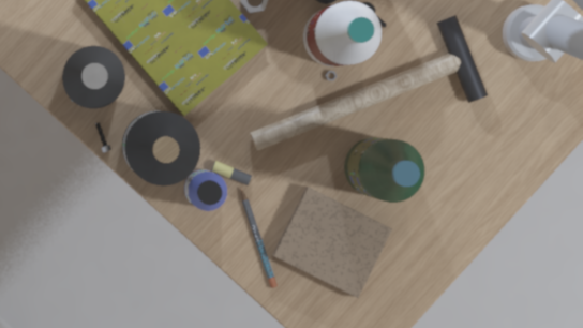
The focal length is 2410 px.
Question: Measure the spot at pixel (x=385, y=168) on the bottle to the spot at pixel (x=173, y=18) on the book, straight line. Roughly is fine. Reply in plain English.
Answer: Straight-line distance, the spot at pixel (x=385, y=168) on the bottle to the spot at pixel (x=173, y=18) on the book: 37cm.

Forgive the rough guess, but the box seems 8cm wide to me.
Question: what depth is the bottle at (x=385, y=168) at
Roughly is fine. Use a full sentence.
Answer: The distance from the camera to the bottle at (x=385, y=168) is 284cm.

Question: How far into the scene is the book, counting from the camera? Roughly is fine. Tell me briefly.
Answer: In camera coordinates, the book has a depth of 306cm.

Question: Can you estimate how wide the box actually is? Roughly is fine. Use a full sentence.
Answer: The span of the box from edge to edge is 12cm.

